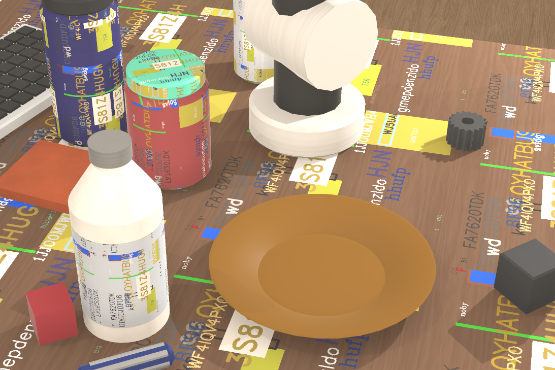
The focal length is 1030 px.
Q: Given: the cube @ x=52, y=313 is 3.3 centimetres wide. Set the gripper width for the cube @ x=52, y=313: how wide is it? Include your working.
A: Real size ≈ 3.3 cm (from the question)
No estimate is needed, so the answer is 3.3 cm.
